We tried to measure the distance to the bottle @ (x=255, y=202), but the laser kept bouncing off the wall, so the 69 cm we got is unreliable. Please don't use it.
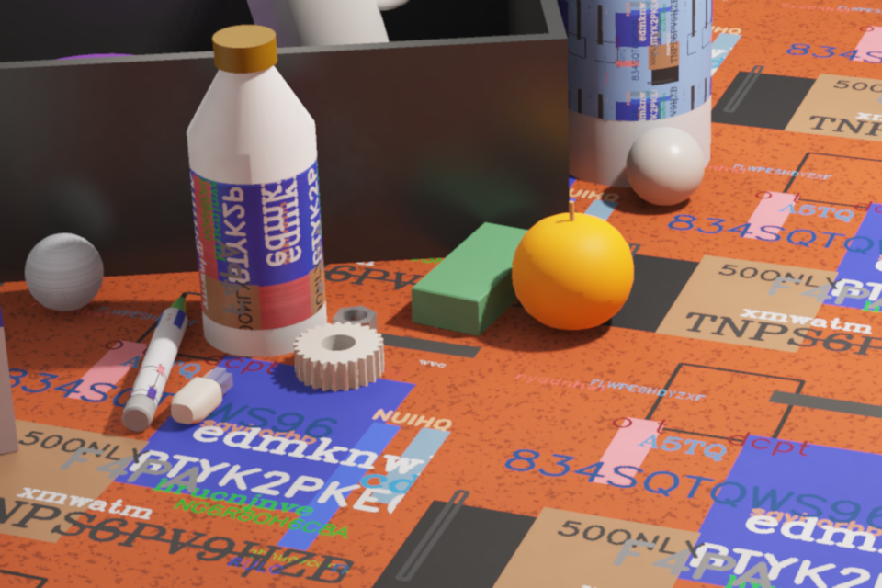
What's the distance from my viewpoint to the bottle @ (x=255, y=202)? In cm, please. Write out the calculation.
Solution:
Real size ≈ 6.1 cm
Endpoints: (192, 195), (318, 186)
Size in the image = √((318 - 192)² + (195 - 186)²) = 126 px
Focal length ≈ 2570 px
Distance = focal length × real size / size in the image = 2570 × 6.1 / 126 = 124.4 cm
